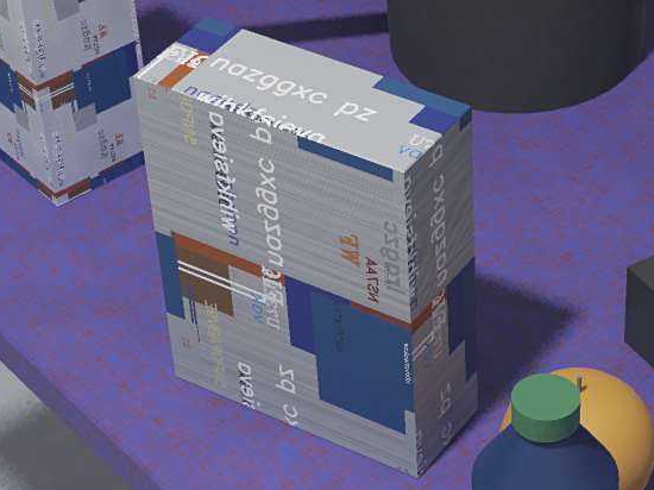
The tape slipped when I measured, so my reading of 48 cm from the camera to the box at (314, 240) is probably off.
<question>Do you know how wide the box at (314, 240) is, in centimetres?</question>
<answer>Roughly 16.8 cm.</answer>
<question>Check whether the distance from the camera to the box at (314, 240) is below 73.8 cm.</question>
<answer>No.</answer>
